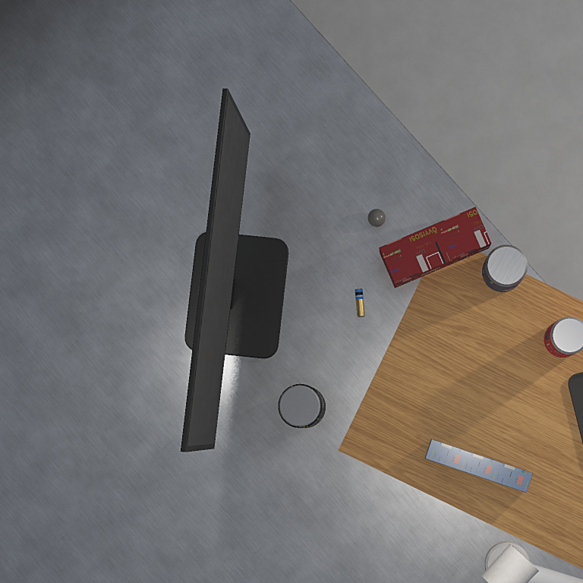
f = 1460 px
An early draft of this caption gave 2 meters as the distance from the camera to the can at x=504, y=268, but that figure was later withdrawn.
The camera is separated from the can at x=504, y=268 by 2.54 meters.
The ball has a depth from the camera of 2.63 meters.
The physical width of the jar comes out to 0.08 meters.
